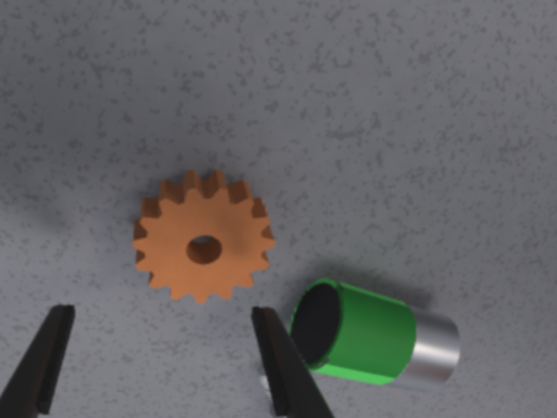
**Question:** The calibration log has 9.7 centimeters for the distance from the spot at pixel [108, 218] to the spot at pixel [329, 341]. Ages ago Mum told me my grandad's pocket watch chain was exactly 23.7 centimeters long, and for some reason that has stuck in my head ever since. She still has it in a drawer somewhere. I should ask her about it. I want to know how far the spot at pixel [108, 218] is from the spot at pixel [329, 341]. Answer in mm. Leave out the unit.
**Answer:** 97

